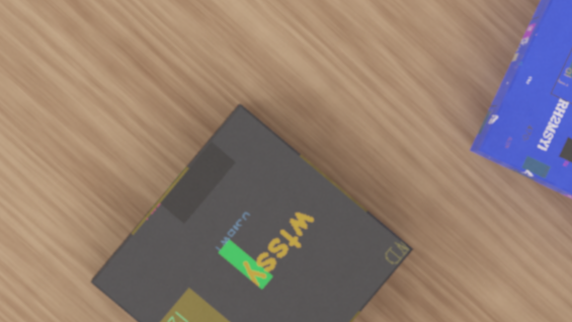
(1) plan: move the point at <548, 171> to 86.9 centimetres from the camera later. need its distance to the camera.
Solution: about 92.7 centimetres
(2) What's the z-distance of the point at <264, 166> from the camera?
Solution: about 92.4 centimetres
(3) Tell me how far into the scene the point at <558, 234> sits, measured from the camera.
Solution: about 95.6 centimetres
